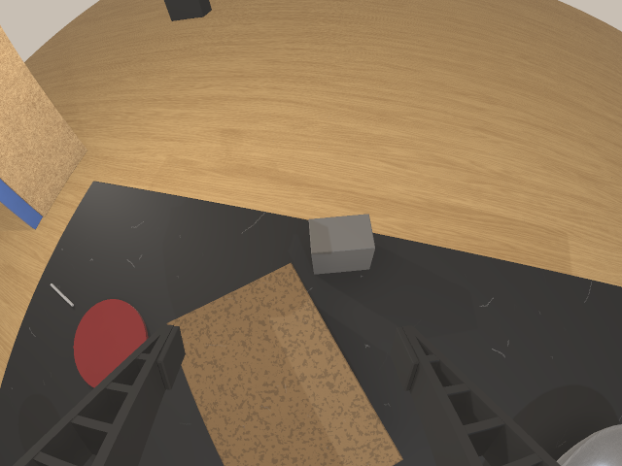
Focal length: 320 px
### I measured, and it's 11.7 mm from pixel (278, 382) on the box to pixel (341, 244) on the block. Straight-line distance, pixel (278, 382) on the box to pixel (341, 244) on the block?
It looks closer to 11.7 cm, so I'd double-check that 11.7 mm.

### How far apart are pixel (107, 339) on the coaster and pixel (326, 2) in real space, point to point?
approximately 260.6 cm

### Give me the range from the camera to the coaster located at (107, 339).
approximately 26 cm

